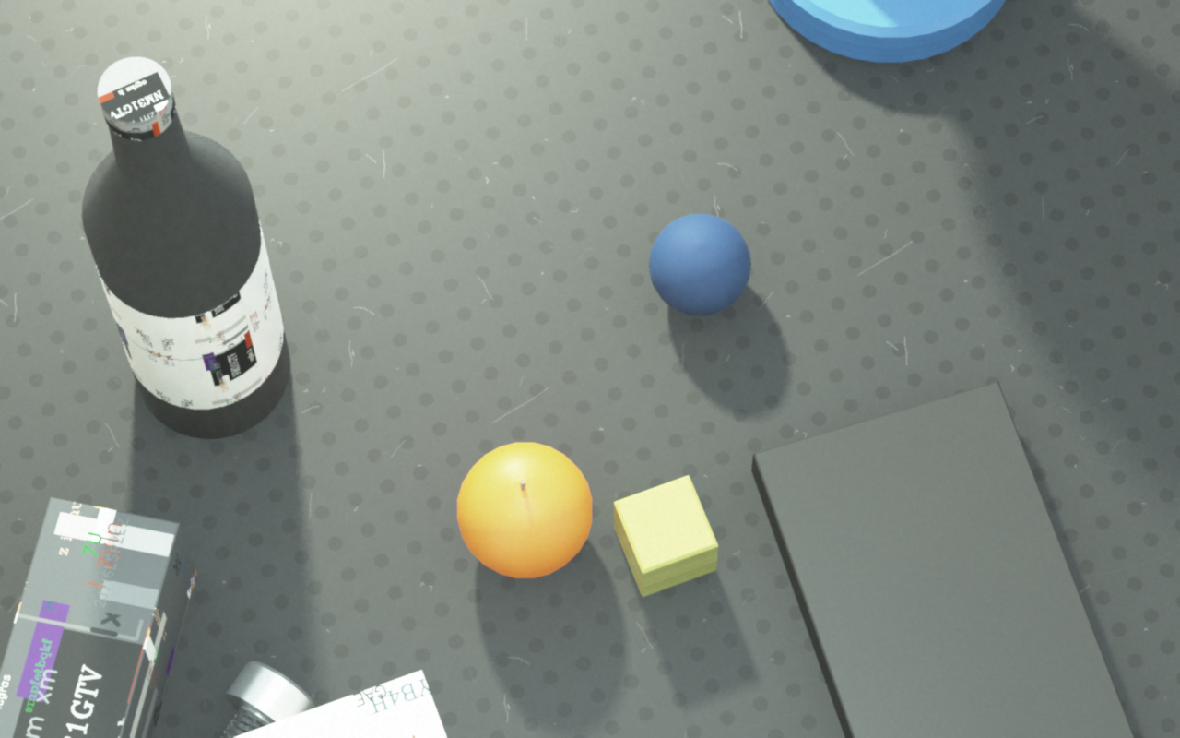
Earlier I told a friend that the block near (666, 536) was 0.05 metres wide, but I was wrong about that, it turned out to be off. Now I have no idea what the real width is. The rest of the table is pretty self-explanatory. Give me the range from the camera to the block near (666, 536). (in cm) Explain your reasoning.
Real size: about 4.2 cm
Opposite edges: (624, 551), (707, 520)
Size in the image = sqrt((707 - 624)^2 + (551 - 520)^2) = 89 px
Focal length: about 3460 px
Distance = focal length * real size / size in the image = 3460 * 4.2 / 89 = 163.3 cm
